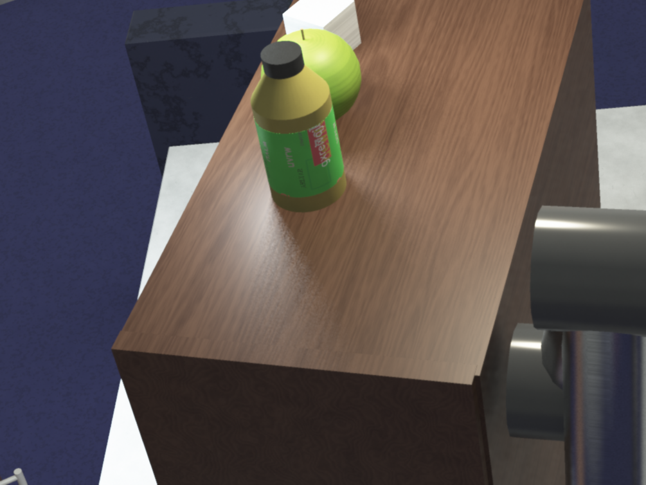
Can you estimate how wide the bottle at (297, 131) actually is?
approx. 5.7 cm

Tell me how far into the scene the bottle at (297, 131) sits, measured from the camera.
approx. 113.3 cm

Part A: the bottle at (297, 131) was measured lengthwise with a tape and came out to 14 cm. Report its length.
14 cm

